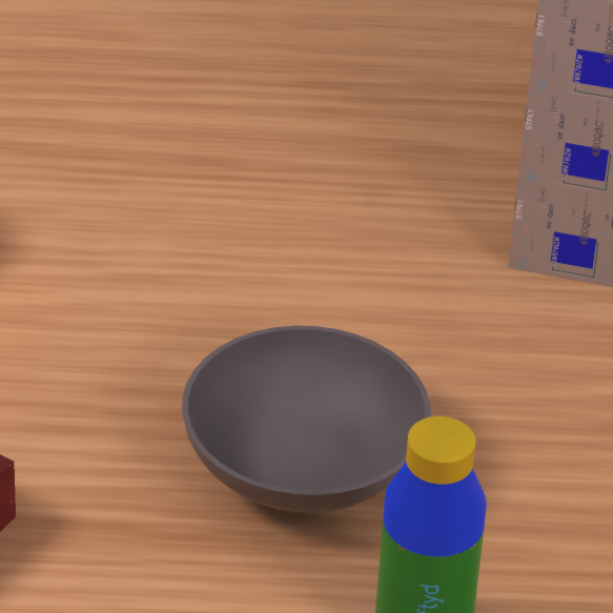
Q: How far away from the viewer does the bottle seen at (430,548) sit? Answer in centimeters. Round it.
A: Approximately 128 cm
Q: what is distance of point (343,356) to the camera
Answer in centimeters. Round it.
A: Approximately 145 cm
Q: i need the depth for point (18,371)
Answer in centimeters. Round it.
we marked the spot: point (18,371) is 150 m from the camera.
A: 150 m can't be right. It looks like about 147 cm.
